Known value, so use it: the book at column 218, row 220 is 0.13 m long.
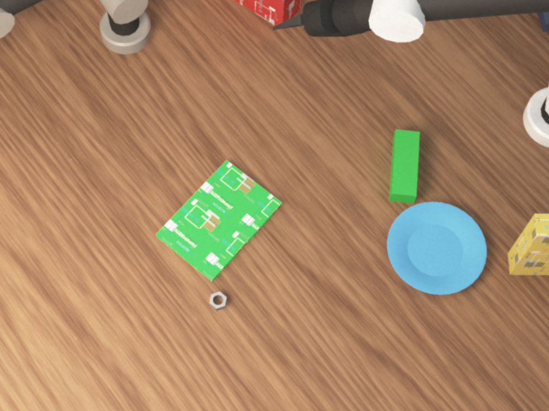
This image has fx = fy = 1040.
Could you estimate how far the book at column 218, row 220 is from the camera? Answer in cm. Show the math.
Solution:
True size ≈ 13.0 cm, as given
Edges: (183, 258), (253, 181)
Apparent size = √((253 − 183)² + (258 − 181)²) = 104 px
Distance from the camera = focal length × true size ÷ apparent size = 1040 × 13.0 ÷ 104 = 130.0 cm
